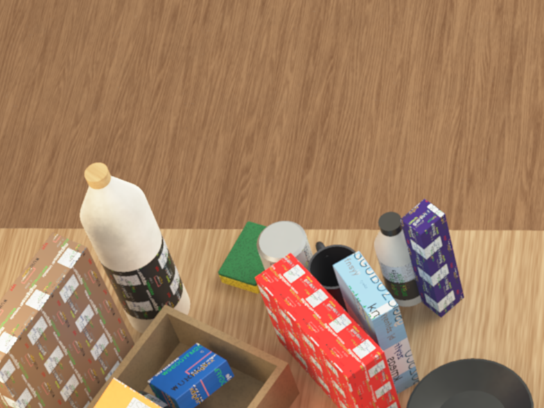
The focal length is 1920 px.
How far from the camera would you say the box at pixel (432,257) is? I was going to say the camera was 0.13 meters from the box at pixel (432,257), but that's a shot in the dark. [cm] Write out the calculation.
Physical size: about 5.6 cm
Edges: (411, 263), (453, 252)
Size in pixels = sqrt((453 - 411)^2 + (263 - 252)^2) = 43 px
Distance from the camera = focal length * physical size / size in pixels = 1920 * 5.6 / 43 = 250.0 cm
